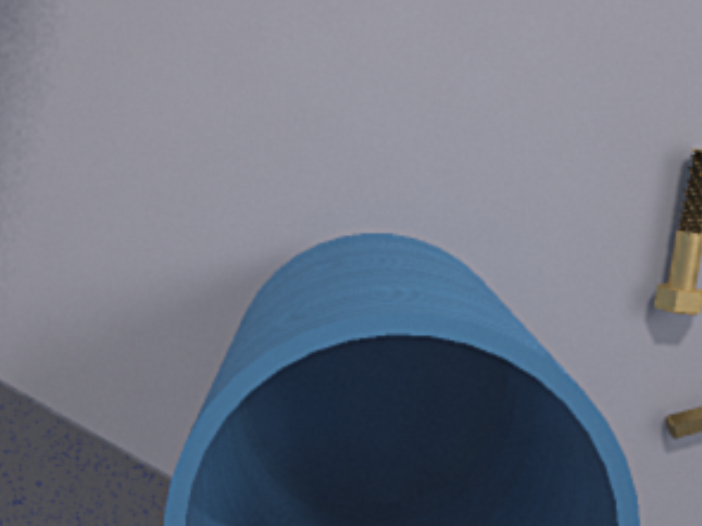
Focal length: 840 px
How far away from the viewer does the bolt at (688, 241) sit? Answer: approximately 18.8 cm
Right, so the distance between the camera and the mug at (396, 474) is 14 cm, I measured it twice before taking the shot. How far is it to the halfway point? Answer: 7 cm
